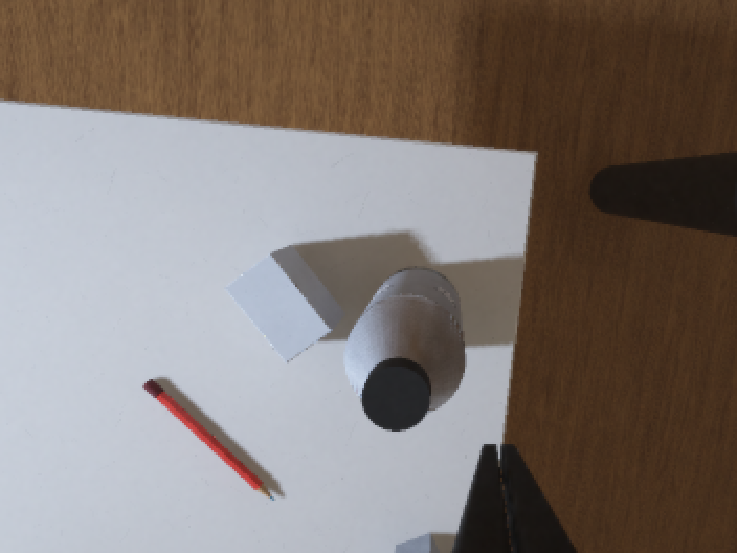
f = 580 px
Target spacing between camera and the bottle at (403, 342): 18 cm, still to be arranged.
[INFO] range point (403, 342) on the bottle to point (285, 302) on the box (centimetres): 13.5
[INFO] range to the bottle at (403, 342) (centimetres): 27.4
